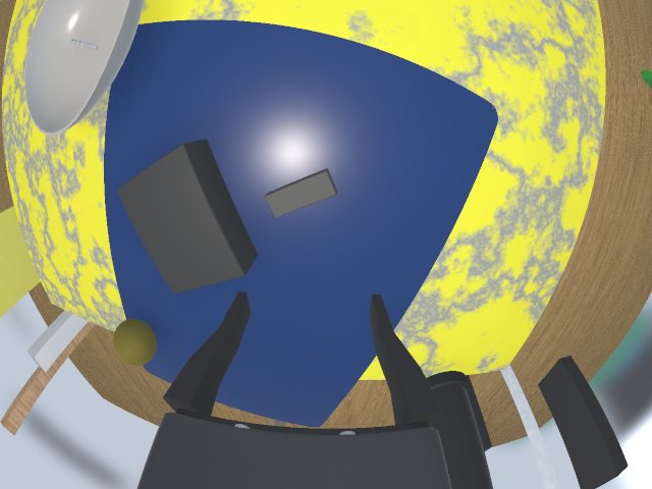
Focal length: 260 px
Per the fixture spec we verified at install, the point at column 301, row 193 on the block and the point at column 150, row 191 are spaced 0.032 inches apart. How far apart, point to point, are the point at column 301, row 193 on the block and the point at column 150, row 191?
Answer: 0.032 inches can't be right. It looks like about 4.8 inches.
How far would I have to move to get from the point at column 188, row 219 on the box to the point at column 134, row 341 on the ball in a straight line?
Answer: ~8.3 inches
